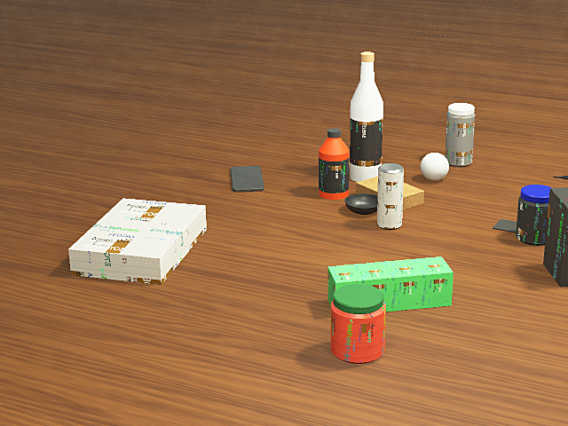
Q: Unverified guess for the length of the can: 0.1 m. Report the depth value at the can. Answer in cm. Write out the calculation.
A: True size ≈ 13.9 cm
Edge pixels: (389, 229), (391, 163)
Apparent size = sqrt((391 - 389)^2 + (229 - 163)^2) = 66 px
Focal length ≈ 1050 px
Depth = focal length * true size / apparent size = 1050 * 13.9 / 66 = 221.1 cm
